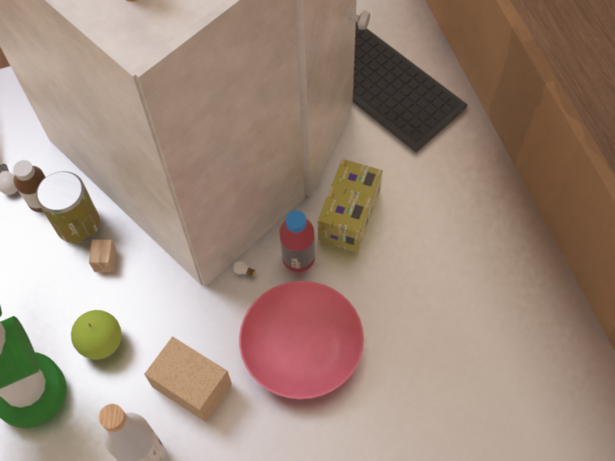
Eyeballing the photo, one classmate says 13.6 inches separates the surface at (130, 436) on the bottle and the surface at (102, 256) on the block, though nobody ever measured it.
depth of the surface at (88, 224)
53.9 inches
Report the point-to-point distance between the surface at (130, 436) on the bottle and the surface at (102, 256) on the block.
14.2 inches
